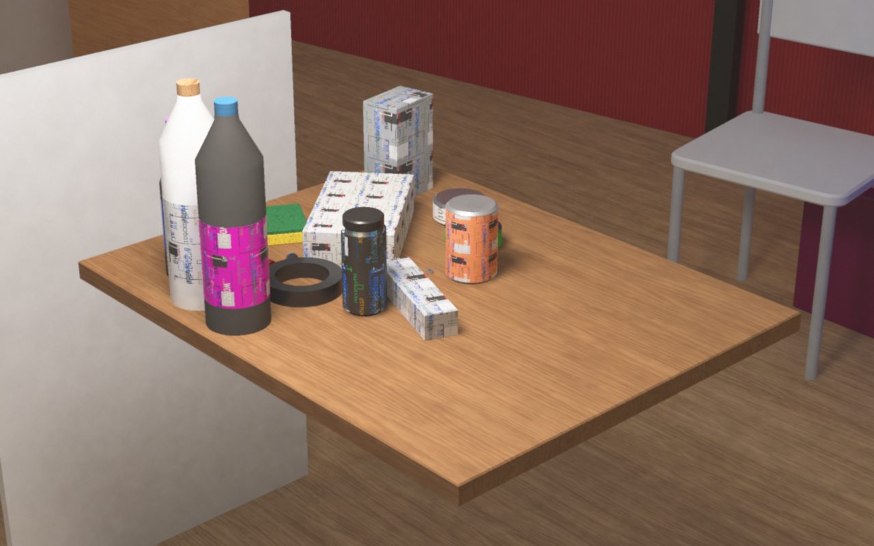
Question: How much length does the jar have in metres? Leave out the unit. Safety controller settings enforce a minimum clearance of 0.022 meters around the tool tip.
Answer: 0.15

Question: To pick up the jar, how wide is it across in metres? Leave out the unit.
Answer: 0.06

